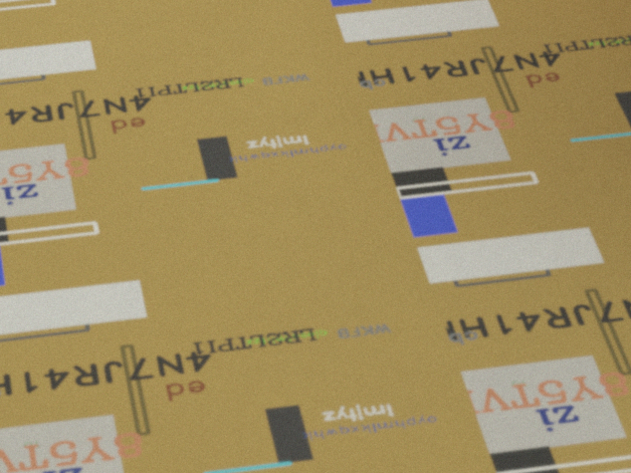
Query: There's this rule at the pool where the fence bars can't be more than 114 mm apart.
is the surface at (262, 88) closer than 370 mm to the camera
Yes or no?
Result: no
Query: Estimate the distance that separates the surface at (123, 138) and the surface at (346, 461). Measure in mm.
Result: 96
